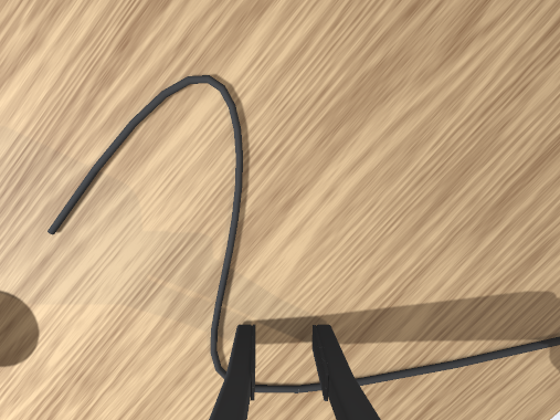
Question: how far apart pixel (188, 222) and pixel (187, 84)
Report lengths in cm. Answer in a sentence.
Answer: It comes to 5.6 cm.

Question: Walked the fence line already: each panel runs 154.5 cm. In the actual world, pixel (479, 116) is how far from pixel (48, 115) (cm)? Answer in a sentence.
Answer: It comes to 17.3 cm.

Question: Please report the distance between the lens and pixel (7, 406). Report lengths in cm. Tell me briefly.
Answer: Around 14.8 cm.

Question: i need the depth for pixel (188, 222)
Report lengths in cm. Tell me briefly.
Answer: 13.4 cm or so.

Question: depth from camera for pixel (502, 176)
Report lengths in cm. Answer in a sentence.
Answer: I'd estimate 13.8 cm.

